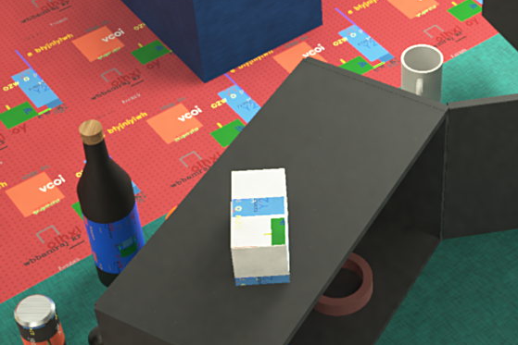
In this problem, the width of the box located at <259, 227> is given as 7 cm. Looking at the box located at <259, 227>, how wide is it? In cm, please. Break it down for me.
True size = 7.0 cm (from the question)
There's nothing to calculate: the width is 7.0 cm.
